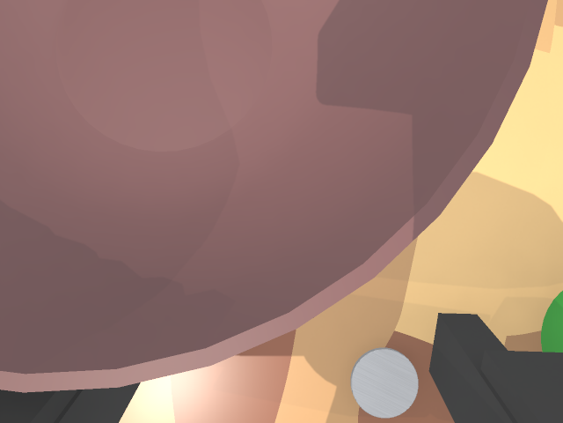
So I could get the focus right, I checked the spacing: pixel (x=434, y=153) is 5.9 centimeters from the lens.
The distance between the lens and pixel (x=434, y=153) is 5.9 centimeters.
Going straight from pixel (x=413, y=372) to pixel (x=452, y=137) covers 7.1 centimeters.
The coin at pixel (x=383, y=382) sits 9.9 centimeters from the camera.
